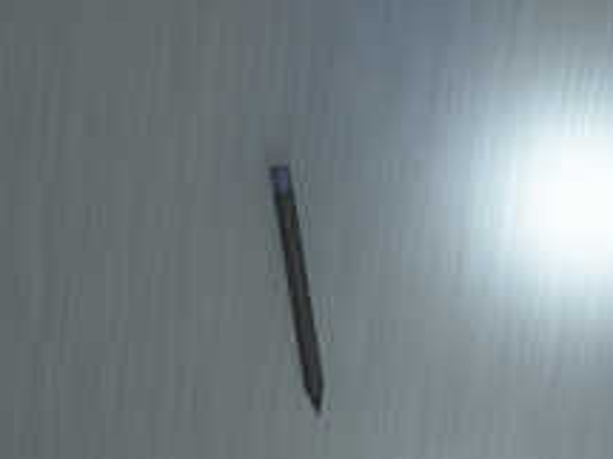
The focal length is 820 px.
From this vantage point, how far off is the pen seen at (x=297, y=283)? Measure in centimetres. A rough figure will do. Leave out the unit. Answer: 38
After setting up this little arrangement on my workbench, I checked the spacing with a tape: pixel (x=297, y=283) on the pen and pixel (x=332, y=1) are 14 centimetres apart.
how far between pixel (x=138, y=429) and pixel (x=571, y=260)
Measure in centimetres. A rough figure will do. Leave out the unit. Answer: 24
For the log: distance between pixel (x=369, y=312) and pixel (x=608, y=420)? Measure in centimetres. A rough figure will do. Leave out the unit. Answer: 14
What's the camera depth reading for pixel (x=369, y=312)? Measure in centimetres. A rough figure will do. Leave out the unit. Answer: 42
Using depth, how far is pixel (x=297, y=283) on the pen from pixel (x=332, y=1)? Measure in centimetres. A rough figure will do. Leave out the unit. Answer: 14
